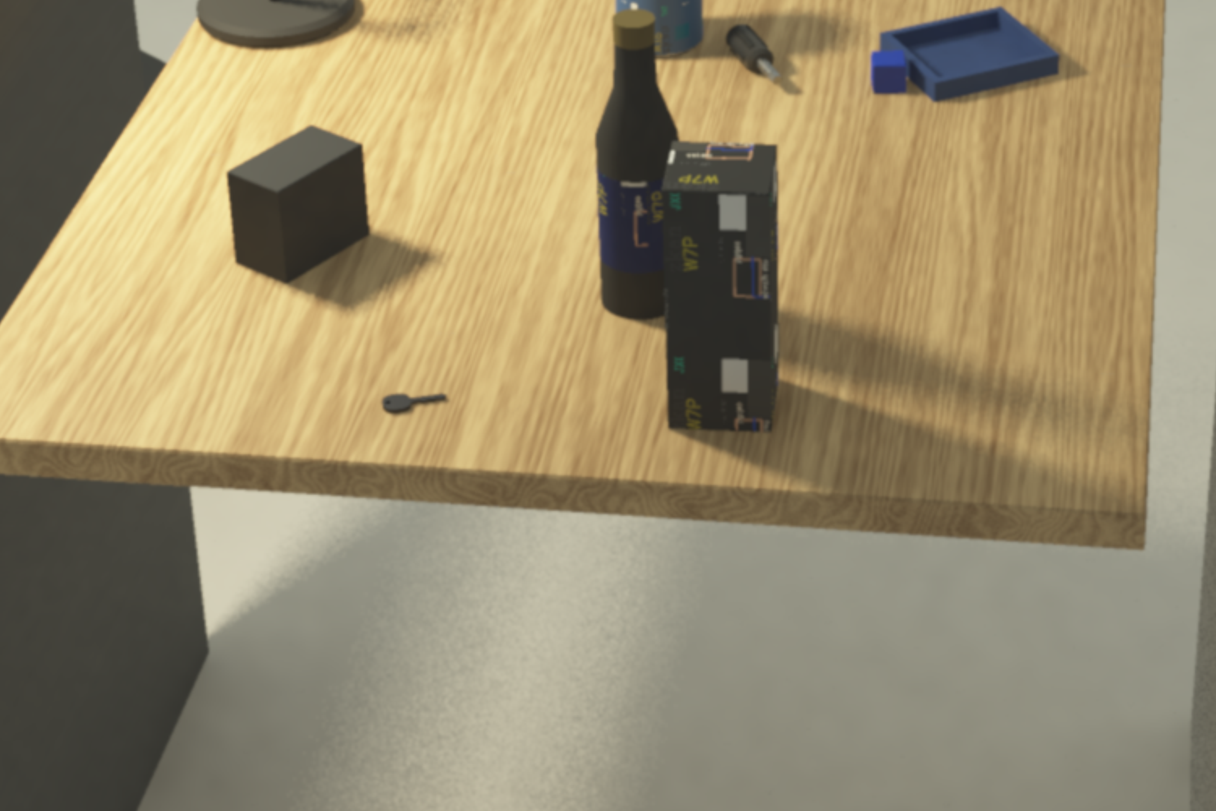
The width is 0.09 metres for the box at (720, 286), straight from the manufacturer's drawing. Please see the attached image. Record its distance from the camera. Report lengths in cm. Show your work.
Real span = 9.0 cm (as stated)
Endpoints: (665, 287), (777, 287)
Apparent span = 777 - 665 = 112 px
Focal length ~ 3140 px
Distance = focal length * real span / apparent span = 3140 * 9.0 / 112 = 252.3 cm
